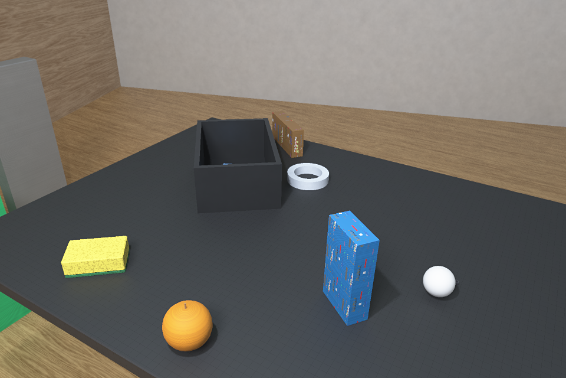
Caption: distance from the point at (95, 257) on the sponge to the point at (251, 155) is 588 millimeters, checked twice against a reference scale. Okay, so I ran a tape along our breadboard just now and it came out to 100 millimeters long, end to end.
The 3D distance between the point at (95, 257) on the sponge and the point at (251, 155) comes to 588 millimeters.
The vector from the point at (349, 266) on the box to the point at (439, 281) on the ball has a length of 196 millimeters.
